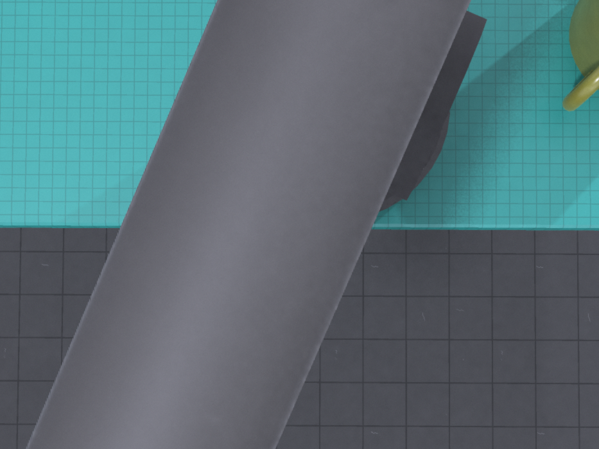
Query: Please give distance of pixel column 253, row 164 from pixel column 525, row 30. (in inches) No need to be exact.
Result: 21
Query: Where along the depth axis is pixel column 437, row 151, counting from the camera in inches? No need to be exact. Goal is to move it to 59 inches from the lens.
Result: 36
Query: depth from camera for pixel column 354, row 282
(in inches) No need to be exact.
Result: 74
